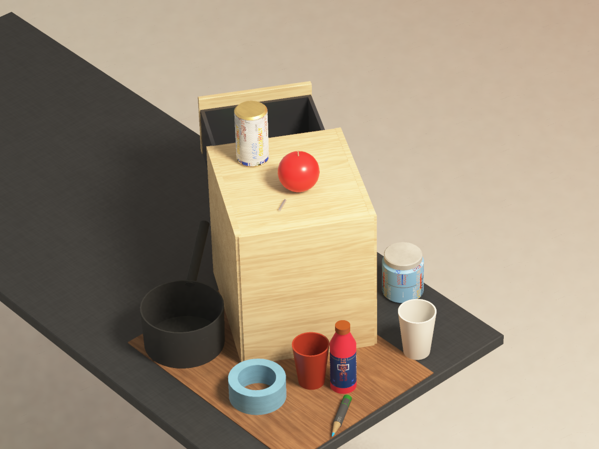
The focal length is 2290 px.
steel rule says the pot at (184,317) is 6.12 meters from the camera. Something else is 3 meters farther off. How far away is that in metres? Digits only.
9.12

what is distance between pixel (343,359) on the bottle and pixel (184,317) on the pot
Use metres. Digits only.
0.54

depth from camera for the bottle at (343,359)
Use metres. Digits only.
5.8

